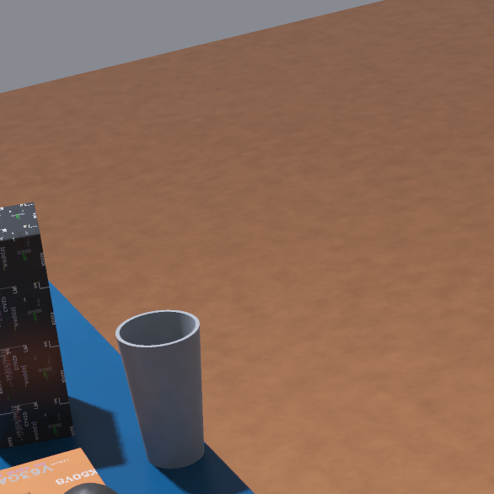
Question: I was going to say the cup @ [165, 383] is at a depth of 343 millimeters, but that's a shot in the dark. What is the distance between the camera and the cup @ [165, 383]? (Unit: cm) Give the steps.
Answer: Actual size ≈ 12.4 cm
Endpoints: (156, 311), (163, 467)
Size in the image = √((163 - 156)² + (467 - 311)²) = 156 px
Focal length ≈ 1550 px
Distance = focal length · actual size / size in the image = 1550 · 12.4 / 156 = 123.2 cm
